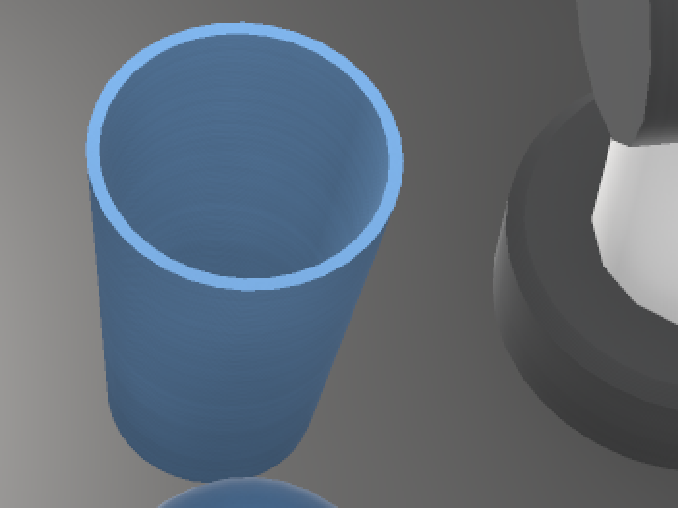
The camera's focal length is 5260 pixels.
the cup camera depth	122 centimeters
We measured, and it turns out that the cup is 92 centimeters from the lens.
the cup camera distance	92 centimeters
